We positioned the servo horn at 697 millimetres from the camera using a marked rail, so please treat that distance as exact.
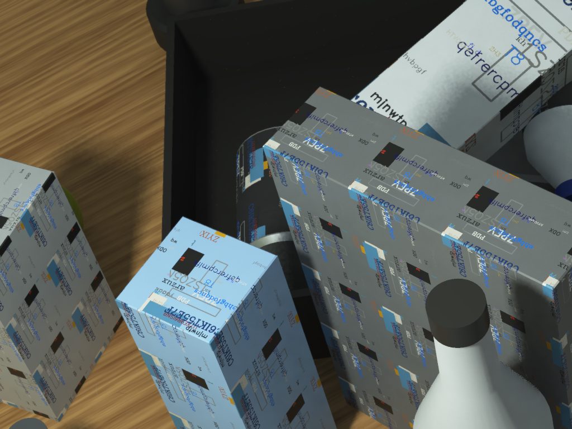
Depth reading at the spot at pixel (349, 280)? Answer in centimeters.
99.2
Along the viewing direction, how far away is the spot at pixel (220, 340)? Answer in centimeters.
94.4
